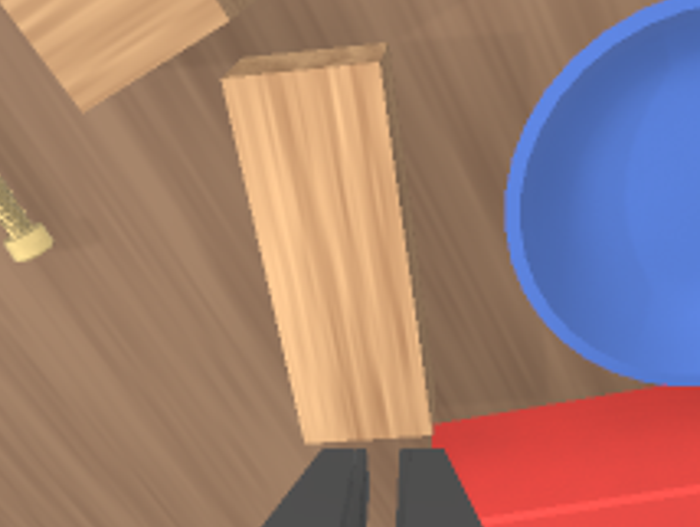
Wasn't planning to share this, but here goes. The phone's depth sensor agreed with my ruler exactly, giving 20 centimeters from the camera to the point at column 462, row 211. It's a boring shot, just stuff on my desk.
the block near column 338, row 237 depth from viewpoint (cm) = 18.7
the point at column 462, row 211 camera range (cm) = 20
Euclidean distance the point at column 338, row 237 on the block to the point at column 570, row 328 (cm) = 5.3
